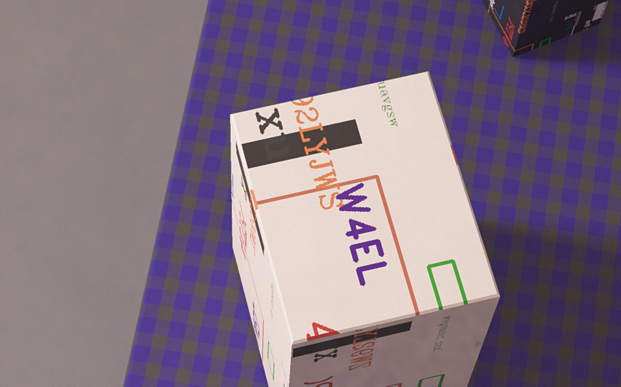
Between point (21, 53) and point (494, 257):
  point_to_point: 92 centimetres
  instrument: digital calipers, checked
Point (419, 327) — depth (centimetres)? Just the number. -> 50.4
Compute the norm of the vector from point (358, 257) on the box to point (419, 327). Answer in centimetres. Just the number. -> 2.6
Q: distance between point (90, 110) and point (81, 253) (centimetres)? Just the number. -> 12.2
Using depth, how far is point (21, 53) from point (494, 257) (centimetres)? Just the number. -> 92
